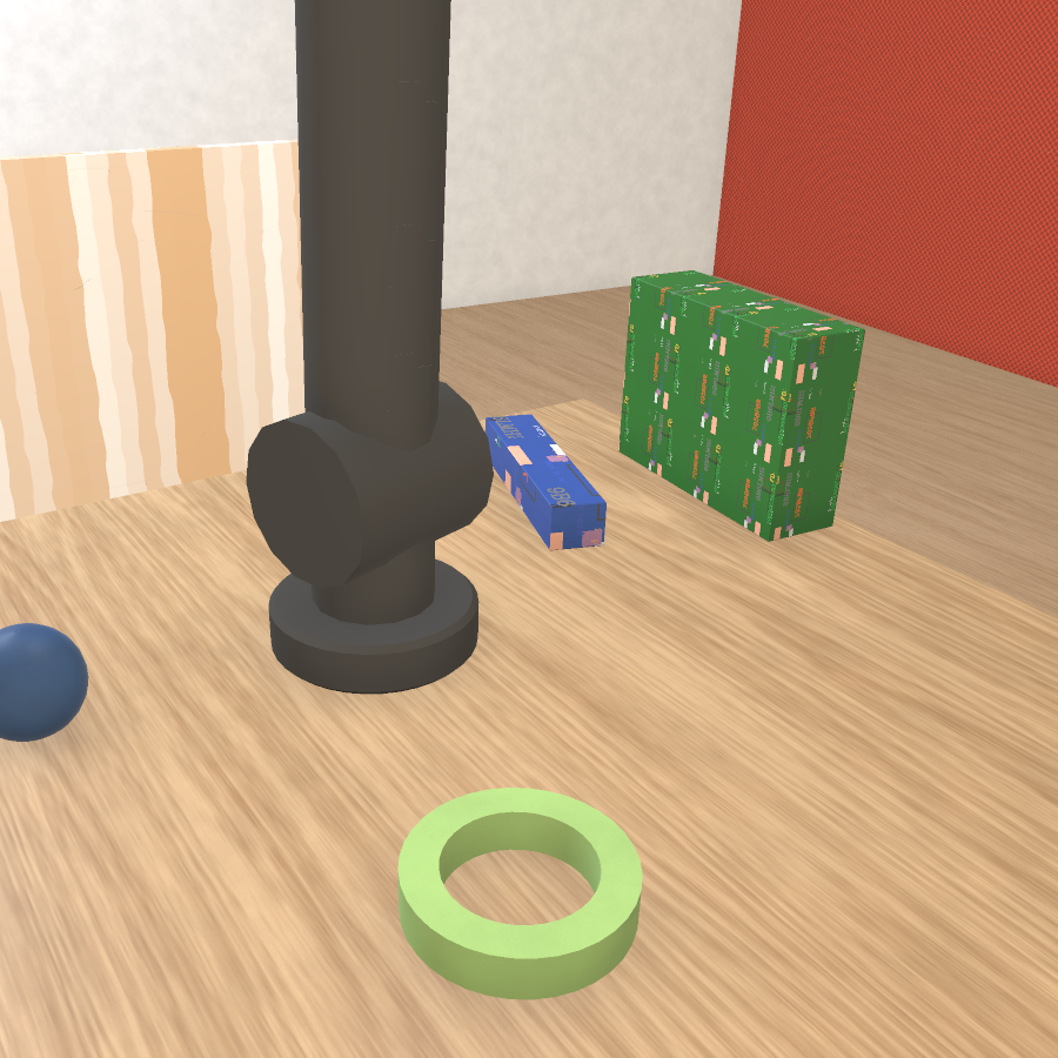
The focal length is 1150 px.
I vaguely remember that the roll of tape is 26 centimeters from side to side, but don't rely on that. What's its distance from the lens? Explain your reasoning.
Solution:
Physical size ≈ 10.9 cm
Edges: (399, 893), (640, 893)
Apparent size = 640 - 399 = 241 px
Distance = focal length · physical size / apparent size = 1150 · 10.9 / 241 = 52.0 cm
